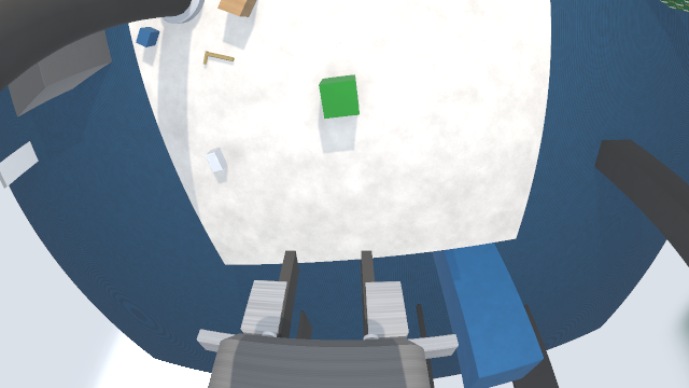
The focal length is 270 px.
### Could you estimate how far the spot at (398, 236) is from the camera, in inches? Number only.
23.1

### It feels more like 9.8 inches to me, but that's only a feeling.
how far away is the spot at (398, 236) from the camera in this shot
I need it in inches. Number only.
23.1

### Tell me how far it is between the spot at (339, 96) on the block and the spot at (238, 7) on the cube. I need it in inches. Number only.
8.1

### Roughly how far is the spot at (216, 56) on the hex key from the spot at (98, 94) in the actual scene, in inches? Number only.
64.5

